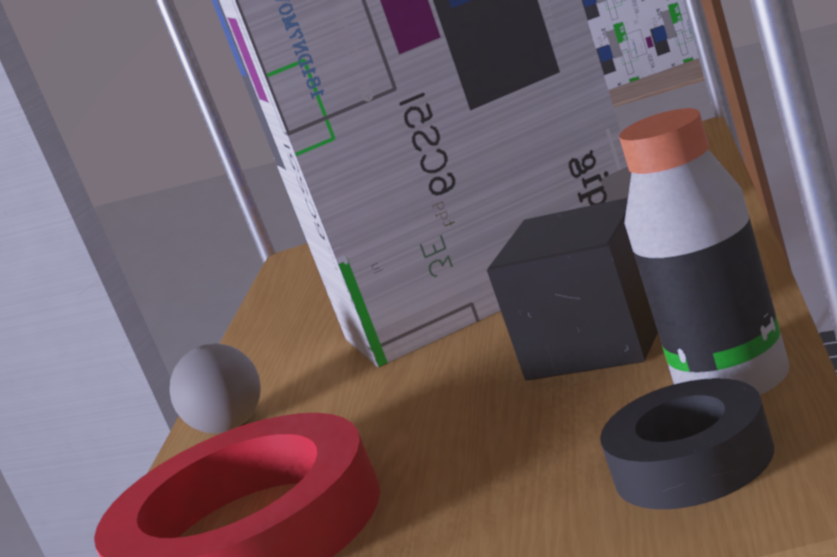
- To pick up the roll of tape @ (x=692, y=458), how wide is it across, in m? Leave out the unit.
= 0.056
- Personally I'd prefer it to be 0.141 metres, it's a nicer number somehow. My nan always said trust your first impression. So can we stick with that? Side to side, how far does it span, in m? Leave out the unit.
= 0.056
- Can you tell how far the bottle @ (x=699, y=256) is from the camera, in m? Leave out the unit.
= 0.513
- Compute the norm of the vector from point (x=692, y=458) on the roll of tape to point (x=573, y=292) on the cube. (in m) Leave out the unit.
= 0.137
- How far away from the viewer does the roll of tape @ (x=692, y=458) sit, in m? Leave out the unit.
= 0.471
